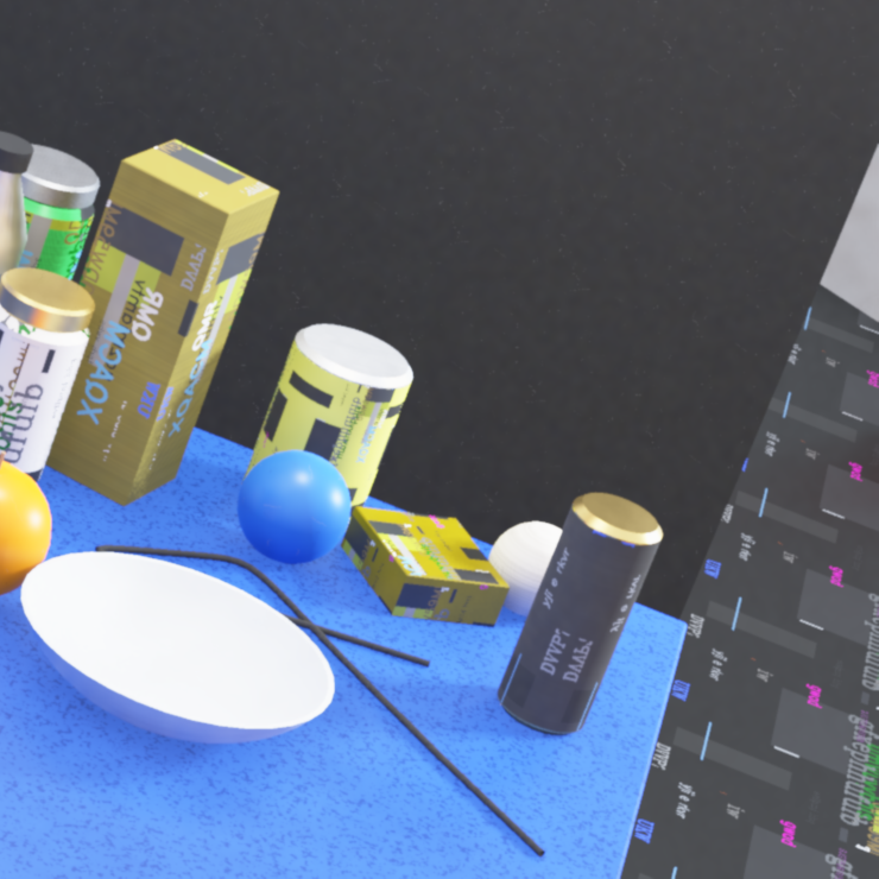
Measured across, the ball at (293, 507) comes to 0.07m.
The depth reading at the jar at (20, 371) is 2.43m.
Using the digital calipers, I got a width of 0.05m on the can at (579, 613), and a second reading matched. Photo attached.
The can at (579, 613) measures 0.05m across.
